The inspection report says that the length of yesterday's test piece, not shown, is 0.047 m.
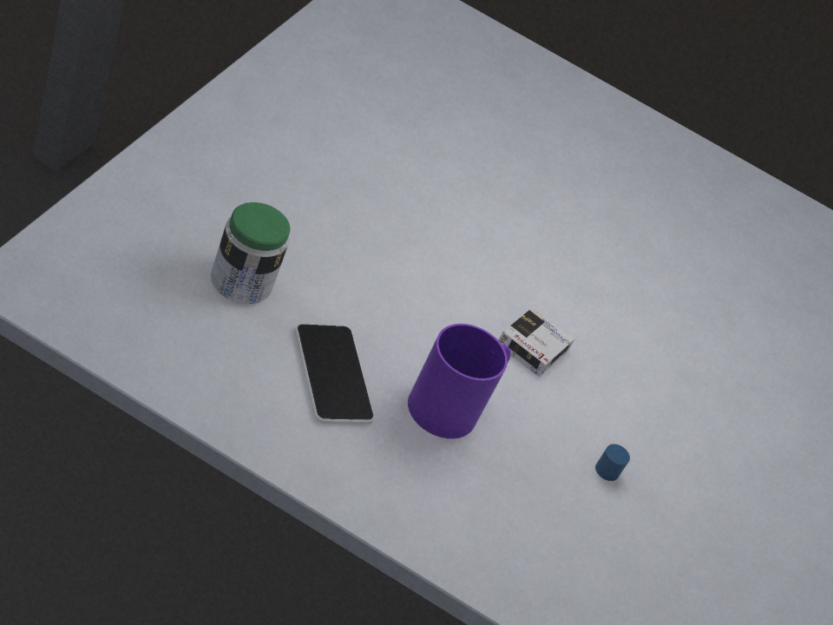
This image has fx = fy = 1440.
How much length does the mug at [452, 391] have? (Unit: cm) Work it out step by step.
Depth: about 175.4 cm
Edges: (431, 433), (483, 329)
Span in the image = sqrt((483 - 431)^2 + (433 - 329)^2) = 116 px
True span = depth * span in the image / focal length = 175.4 * 116 / 1440 = 14.1 cm
